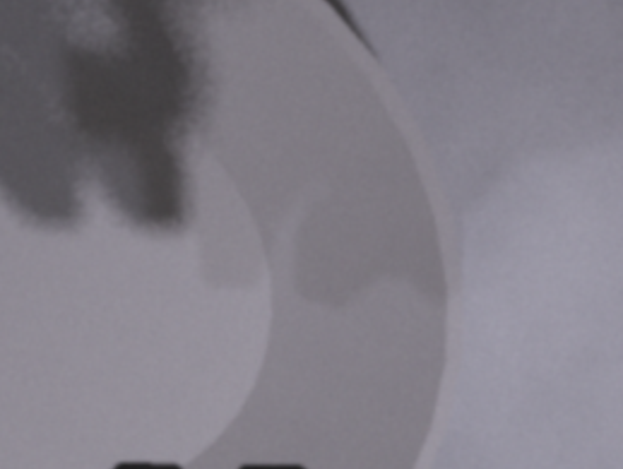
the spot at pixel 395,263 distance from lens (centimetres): 18.7
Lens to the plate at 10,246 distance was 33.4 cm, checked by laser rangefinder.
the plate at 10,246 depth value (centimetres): 33.4
